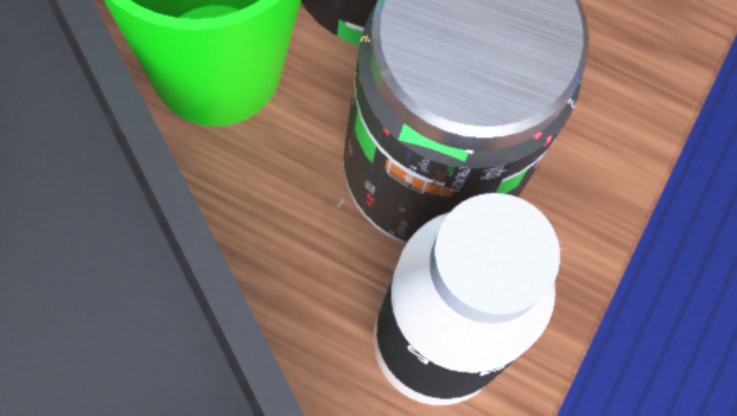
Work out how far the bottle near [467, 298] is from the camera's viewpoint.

0.303 m

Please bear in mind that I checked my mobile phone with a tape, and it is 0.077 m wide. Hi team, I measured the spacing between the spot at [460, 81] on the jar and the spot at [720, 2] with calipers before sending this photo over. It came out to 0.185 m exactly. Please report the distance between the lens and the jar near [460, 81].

0.34 m

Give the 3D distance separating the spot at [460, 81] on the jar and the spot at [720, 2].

0.185 m

